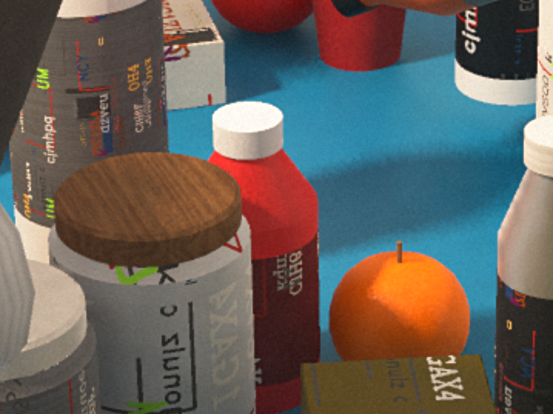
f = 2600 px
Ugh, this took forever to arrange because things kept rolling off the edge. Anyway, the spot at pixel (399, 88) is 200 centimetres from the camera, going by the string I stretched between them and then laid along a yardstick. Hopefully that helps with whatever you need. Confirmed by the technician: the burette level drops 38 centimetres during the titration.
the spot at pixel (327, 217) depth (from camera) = 182 centimetres.
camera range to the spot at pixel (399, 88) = 200 centimetres.
